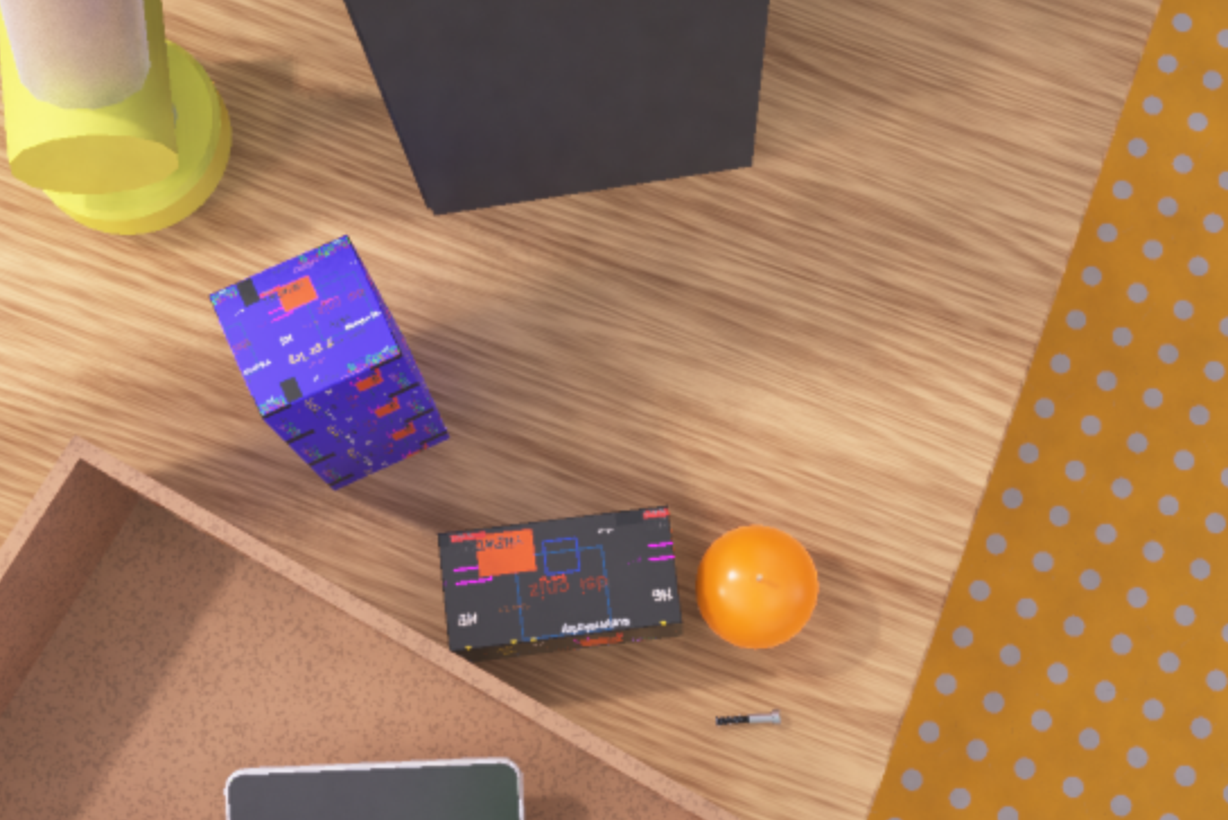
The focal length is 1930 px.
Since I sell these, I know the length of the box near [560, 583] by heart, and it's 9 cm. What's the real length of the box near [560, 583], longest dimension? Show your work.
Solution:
Real size = 9.0 cm (given)
So the length is 9.0 cm.
